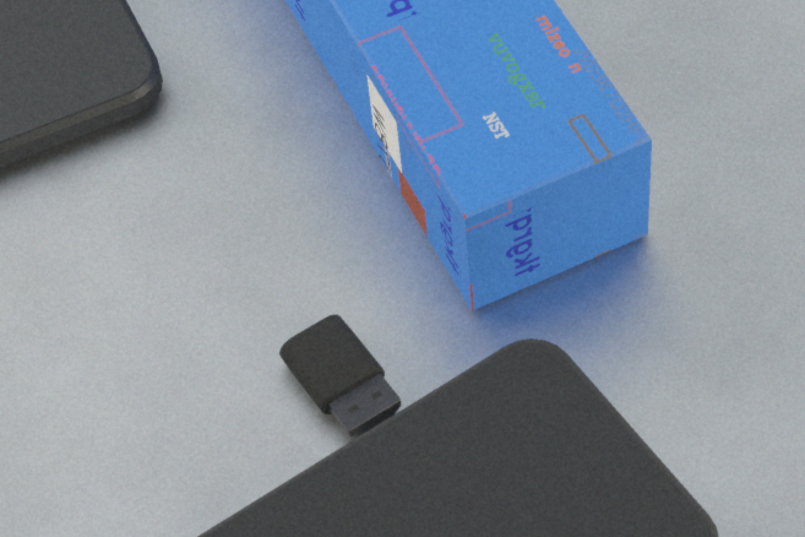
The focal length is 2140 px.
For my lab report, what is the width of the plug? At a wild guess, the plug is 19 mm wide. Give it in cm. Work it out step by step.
Depth ≈ 48.8 cm
Endpoints: (313, 398), (370, 354)
Size in pixels = √((370 − 313)² + (398 − 354)²) = 72 px
Actual size = depth × size in pixels ÷ focal length = 48.8 × 72 ÷ 2140 = 1.6 cm
